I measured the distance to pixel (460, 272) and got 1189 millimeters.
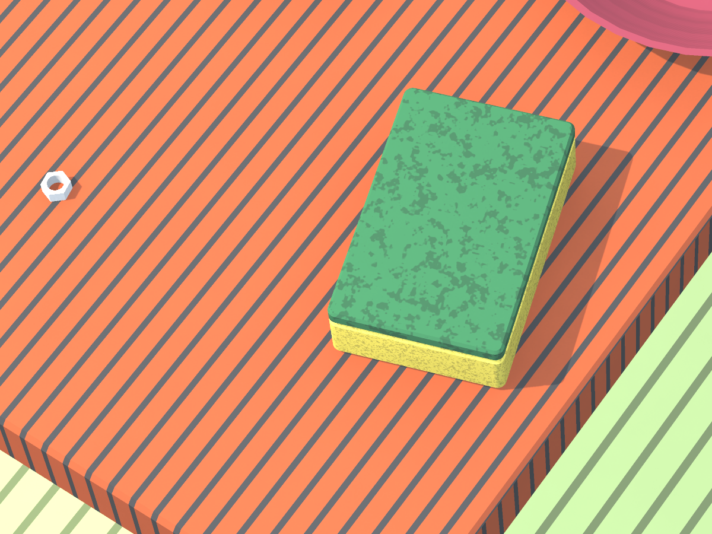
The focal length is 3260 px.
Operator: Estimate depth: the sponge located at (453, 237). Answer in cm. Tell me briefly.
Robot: It's 119.7 cm away.
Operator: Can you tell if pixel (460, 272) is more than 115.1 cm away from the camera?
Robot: yes
